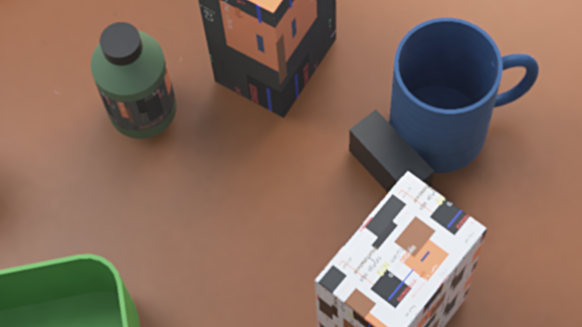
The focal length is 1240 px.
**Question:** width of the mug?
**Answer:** 9 cm

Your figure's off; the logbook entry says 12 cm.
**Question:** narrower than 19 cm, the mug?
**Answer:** Yes

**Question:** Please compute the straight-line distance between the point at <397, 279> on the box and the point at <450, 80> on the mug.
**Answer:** 35 cm

